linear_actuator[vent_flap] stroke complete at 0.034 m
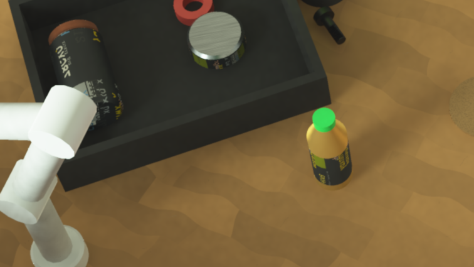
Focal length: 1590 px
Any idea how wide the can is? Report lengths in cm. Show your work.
Distance from the camera ≈ 232.9 cm
Edges: (188, 48), (244, 32)
Apparent size = √((244 - 188)² + (48 - 32)²) = 58 px
Real size = distance from the camera · apparent size / focal length = 232.9 · 58 / 1590 = 8.5 cm
